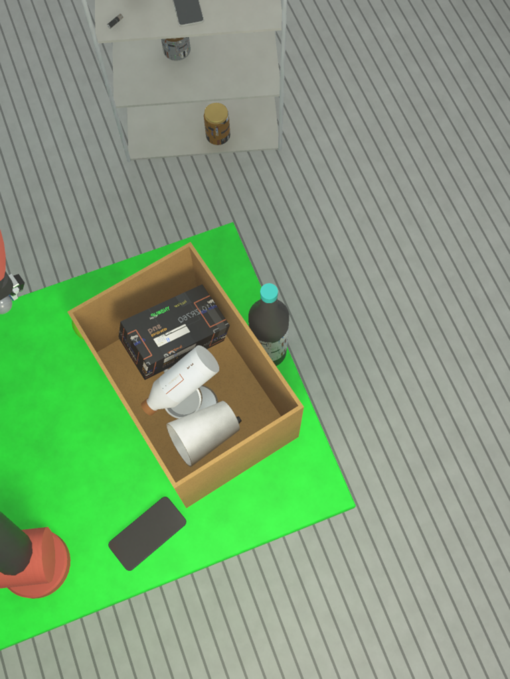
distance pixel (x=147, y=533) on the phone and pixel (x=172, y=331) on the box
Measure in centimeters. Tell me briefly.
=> Estimated: 39 cm.
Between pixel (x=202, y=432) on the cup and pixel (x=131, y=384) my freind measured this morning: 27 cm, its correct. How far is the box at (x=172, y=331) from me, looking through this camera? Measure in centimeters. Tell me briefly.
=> Depth: 145 cm.
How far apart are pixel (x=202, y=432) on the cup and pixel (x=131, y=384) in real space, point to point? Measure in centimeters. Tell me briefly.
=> Based on your figure, 27 cm.
